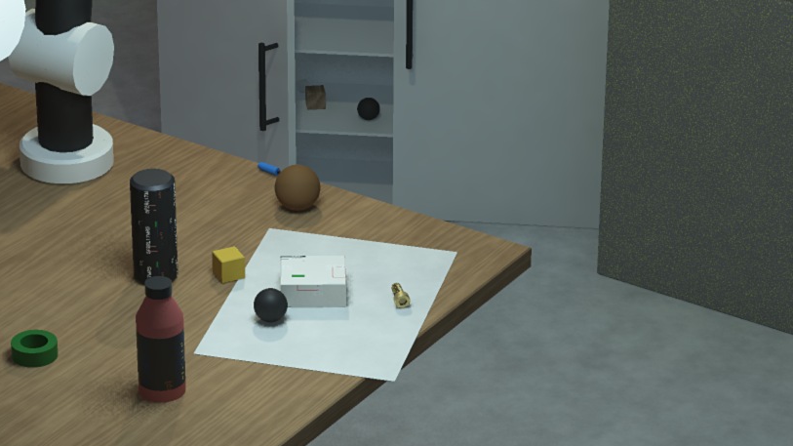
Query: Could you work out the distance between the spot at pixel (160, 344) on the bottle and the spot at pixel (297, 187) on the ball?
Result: roughly 0.46 metres
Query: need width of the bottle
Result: I'd estimate 0.05 metres.
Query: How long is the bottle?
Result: Estimated 0.14 metres.
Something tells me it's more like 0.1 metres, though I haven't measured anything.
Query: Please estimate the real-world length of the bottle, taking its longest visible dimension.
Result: 0.14 metres or so.
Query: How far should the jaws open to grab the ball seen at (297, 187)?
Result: About 0.05 metres.
